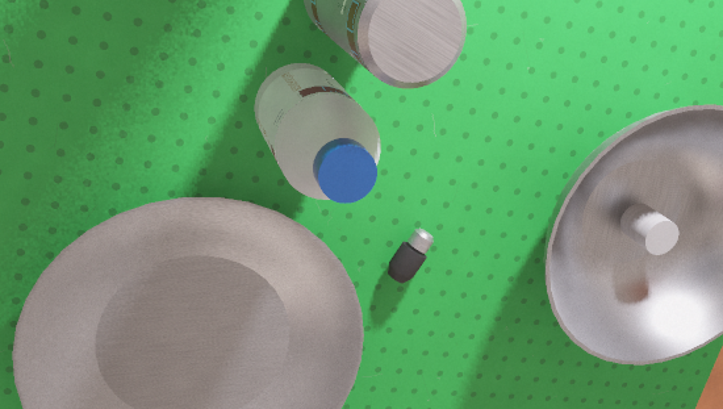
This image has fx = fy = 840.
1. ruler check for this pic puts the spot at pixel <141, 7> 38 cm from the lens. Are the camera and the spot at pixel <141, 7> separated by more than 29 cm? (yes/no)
Yes
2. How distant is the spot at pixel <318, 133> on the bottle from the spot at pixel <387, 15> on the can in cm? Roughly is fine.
~6 cm
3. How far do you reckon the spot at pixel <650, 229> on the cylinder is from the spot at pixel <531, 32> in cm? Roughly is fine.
~13 cm
